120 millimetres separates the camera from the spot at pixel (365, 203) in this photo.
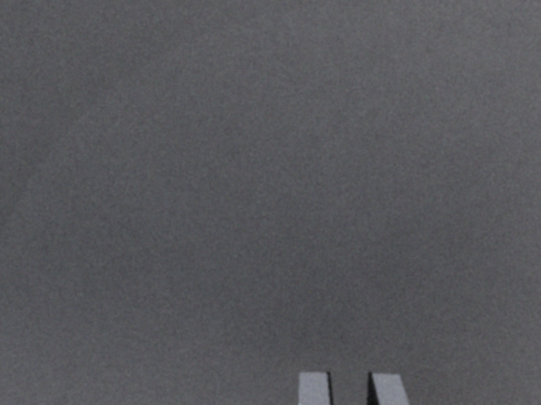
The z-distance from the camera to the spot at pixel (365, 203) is 120 millimetres.
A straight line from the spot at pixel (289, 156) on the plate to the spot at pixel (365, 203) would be 18 millimetres long.
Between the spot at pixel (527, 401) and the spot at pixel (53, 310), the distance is 99 millimetres.
